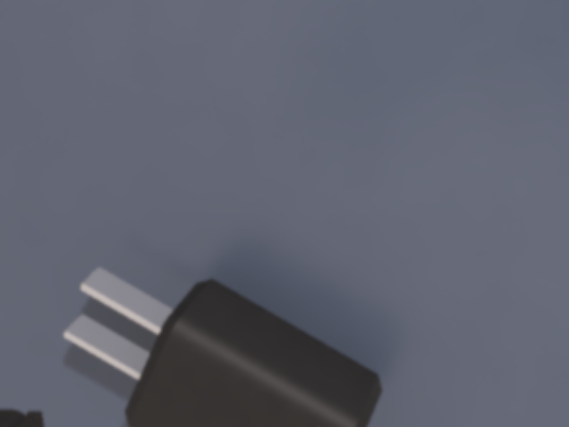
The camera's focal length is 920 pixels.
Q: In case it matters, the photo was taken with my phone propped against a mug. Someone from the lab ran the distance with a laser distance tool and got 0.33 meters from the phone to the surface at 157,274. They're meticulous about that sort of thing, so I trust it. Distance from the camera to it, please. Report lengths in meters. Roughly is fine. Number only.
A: 0.33
